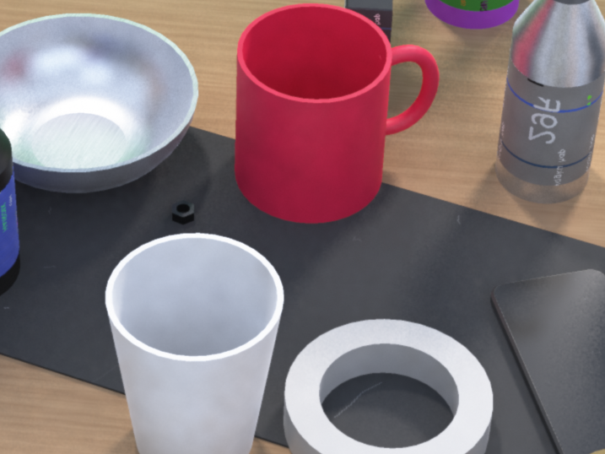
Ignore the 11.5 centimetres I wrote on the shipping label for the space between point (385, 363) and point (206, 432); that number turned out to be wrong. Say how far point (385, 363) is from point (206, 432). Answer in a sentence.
A straight line from point (385, 363) to point (206, 432) would be 13.6 centimetres long.
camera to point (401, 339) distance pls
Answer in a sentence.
Point (401, 339) has a depth from the camera of 126.6 centimetres.
